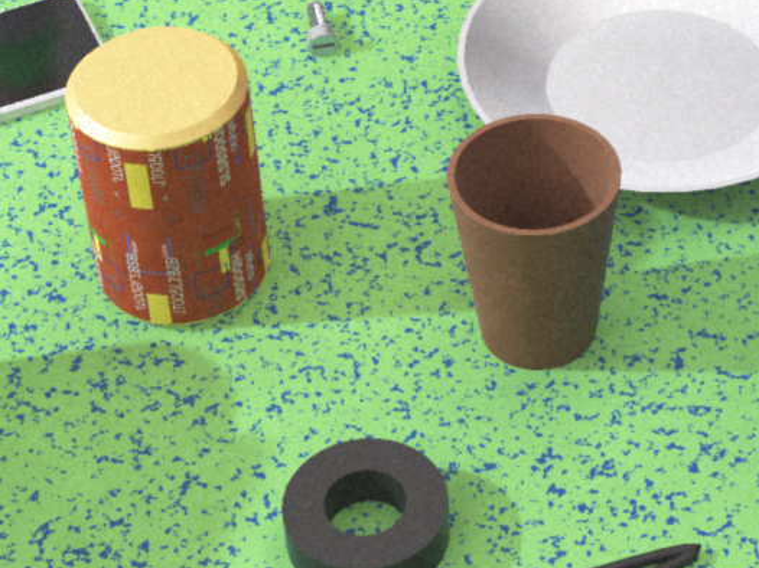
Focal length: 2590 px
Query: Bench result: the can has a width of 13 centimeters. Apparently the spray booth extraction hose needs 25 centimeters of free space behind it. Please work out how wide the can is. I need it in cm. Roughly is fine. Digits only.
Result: 13
